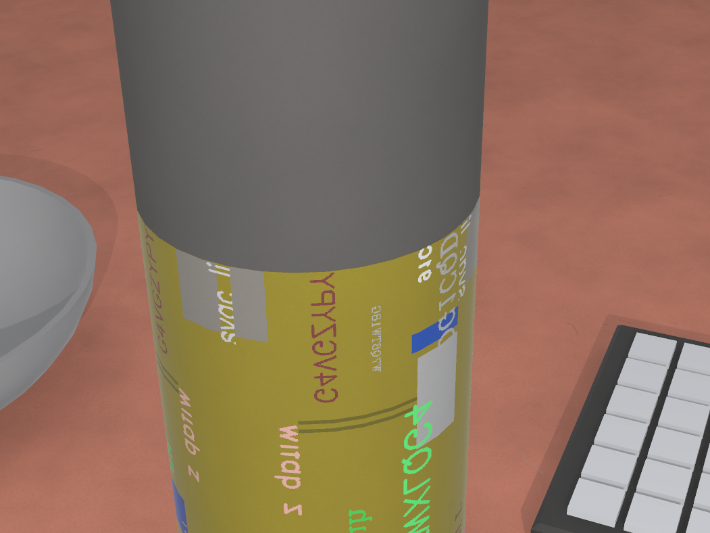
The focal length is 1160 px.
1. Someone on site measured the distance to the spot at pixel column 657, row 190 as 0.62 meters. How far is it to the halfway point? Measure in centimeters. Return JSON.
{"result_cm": 31}
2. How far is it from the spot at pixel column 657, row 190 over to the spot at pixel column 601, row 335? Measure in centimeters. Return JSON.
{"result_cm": 14.3}
